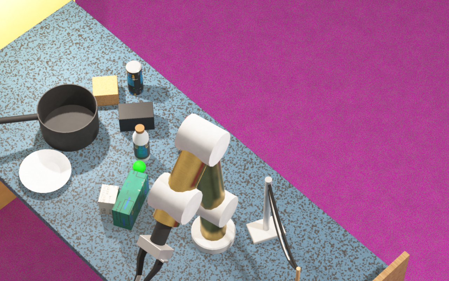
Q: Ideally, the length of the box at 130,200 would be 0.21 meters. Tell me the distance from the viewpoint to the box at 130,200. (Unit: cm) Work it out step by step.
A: True span ≈ 18.6 cm
Edges: (118, 226), (142, 172)
Apparent span = √((142 − 118)² + (226 − 172)²) = 59 px
Focal length ≈ 1270 px
Depth = focal length × true span ÷ apparent span = 1270 × 18.6 ÷ 59 = 400.4 cm
